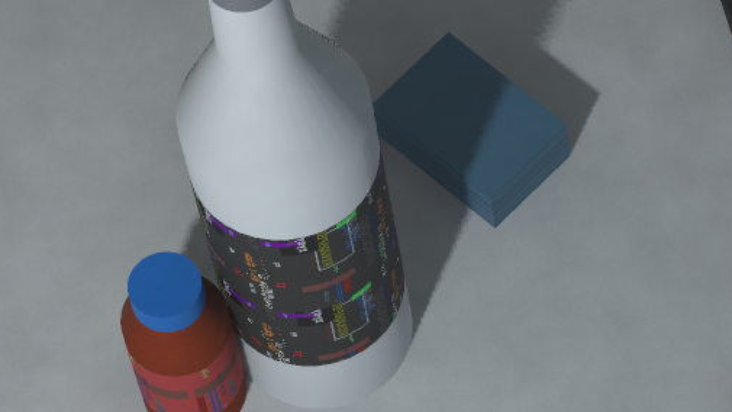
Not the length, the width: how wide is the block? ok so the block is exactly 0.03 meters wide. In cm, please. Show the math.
Physical size: about 3.0 cm (as stated)
So the width is 3.0 cm.
